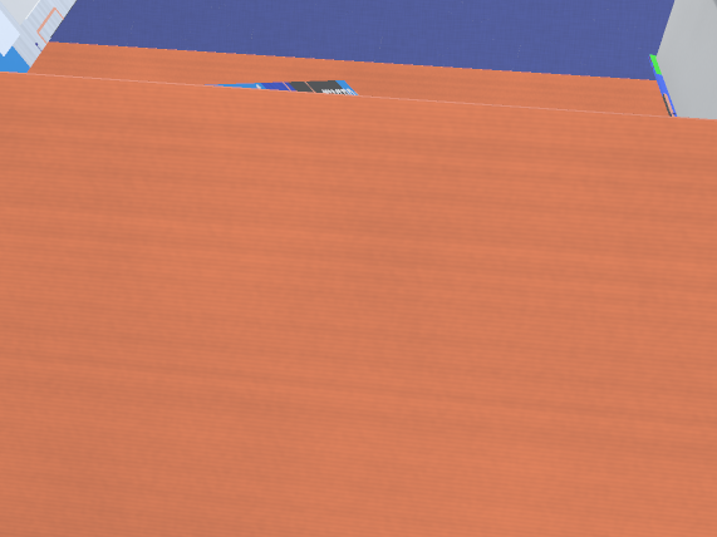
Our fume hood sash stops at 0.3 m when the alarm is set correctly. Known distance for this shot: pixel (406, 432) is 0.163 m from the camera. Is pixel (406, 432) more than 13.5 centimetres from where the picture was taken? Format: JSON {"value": true}
